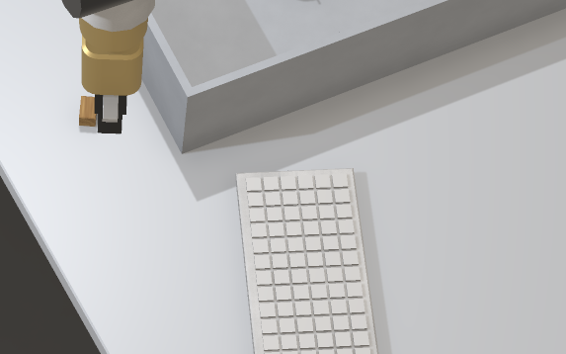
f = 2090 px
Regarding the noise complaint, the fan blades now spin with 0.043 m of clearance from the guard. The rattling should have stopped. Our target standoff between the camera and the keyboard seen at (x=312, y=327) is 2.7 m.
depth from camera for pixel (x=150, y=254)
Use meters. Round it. Close to 2.2 m.
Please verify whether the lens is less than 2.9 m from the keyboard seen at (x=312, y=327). yes
